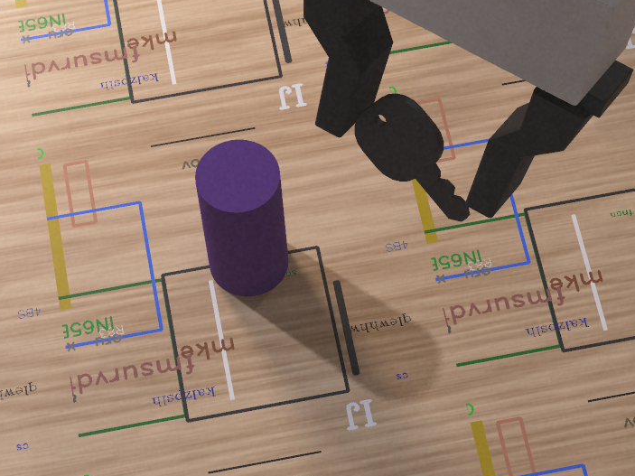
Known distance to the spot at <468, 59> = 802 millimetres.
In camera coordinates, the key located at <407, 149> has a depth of 499 millimetres.
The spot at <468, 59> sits 802 millimetres from the camera.
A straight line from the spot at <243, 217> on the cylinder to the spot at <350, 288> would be 64 millimetres long.
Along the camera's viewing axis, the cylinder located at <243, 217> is 710 millimetres out.
